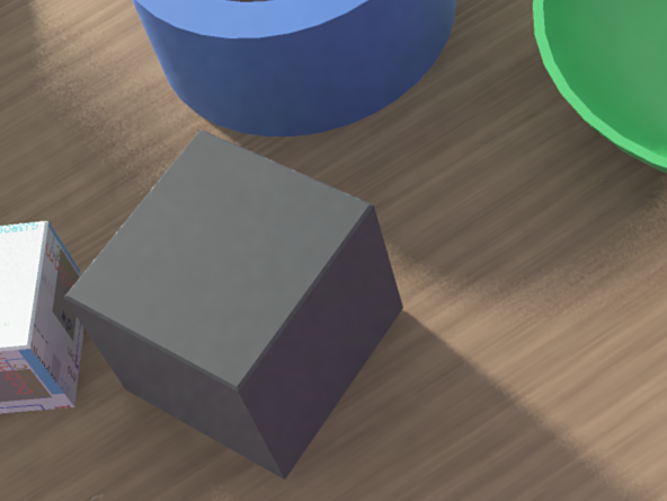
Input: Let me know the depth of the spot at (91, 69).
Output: 48.3 cm
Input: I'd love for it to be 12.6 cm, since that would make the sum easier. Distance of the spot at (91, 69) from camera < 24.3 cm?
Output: nope
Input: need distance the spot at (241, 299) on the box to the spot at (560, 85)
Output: 11.6 cm
